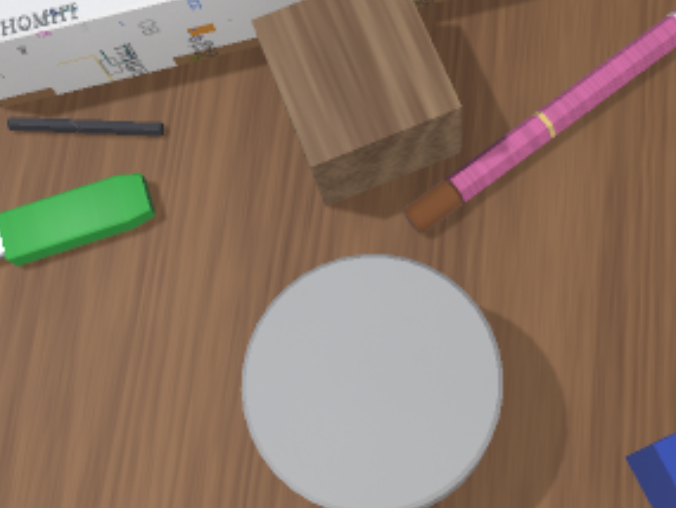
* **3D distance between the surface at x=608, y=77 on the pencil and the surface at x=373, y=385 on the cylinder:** 4 in
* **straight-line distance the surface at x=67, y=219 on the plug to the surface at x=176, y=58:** 2 in
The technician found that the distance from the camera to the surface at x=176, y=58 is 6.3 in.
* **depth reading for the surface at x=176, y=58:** 6.3 in
